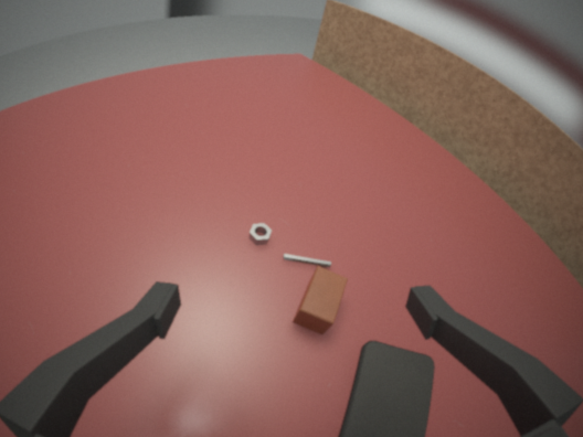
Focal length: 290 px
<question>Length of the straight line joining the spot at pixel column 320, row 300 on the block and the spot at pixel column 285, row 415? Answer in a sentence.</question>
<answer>Going straight from the spot at pixel column 320, row 300 on the block to the spot at pixel column 285, row 415 covers 0.097 m.</answer>
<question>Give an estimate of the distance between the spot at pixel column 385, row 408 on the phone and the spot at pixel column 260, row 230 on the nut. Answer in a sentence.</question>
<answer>The segment joining the spot at pixel column 385, row 408 on the phone and the spot at pixel column 260, row 230 on the nut has a length of 0.206 m.</answer>
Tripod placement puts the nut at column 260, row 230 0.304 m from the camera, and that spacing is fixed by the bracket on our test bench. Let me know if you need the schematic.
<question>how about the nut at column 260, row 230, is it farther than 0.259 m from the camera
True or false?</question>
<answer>true</answer>
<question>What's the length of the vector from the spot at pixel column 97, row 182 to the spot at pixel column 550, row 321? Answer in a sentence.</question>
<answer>Between the spot at pixel column 97, row 182 and the spot at pixel column 550, row 321, the distance is 0.656 m.</answer>
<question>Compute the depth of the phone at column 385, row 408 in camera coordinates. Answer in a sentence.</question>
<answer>The distance from the camera to the phone at column 385, row 408 is 0.201 m.</answer>
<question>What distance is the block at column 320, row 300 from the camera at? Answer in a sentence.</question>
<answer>The distance from the camera to the block at column 320, row 300 is 0.235 m.</answer>
